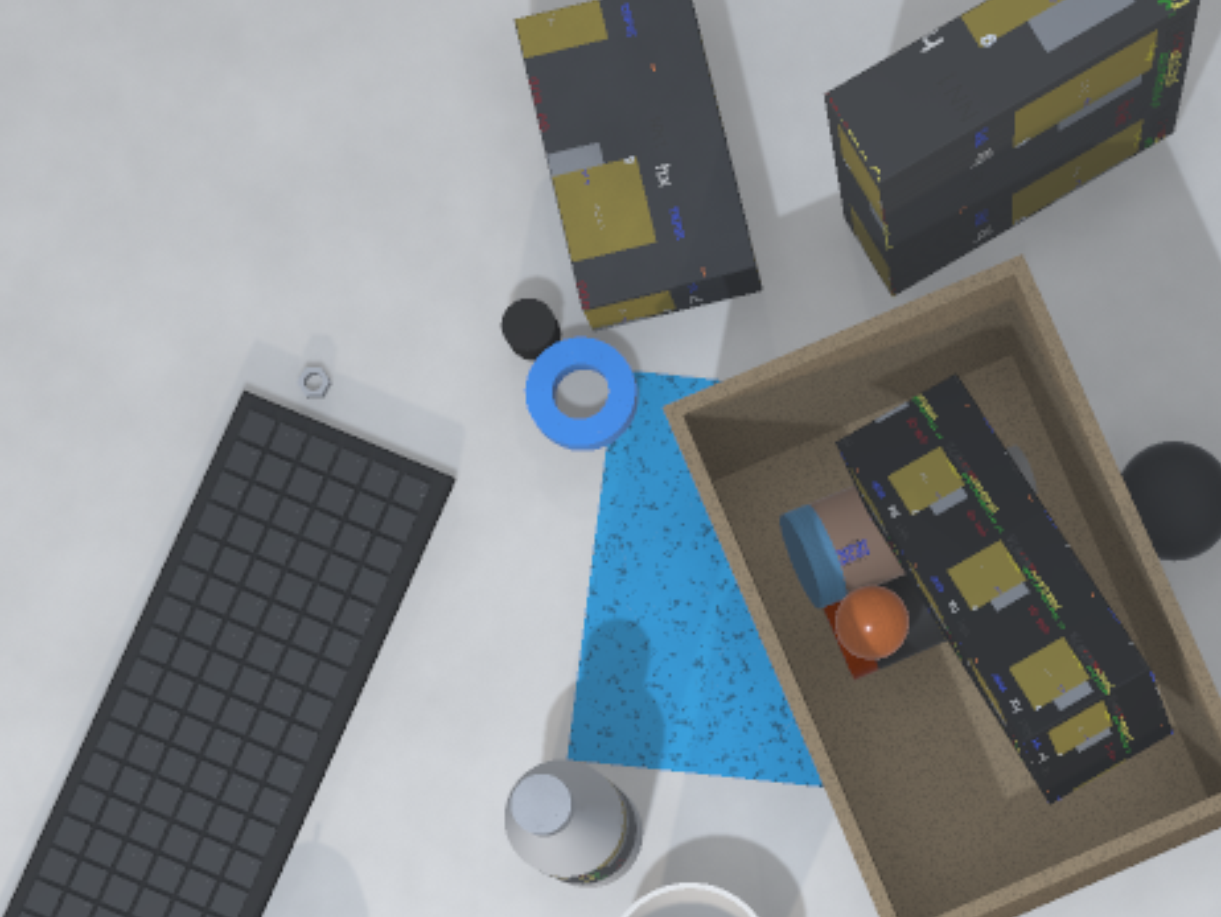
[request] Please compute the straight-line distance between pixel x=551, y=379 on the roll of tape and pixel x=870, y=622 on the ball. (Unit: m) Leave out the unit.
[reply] 0.25
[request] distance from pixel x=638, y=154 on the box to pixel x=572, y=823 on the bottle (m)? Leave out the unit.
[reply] 0.4
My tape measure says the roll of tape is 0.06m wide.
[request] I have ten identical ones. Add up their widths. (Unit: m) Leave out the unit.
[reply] 0.6
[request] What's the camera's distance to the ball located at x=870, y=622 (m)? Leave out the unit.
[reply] 1.91
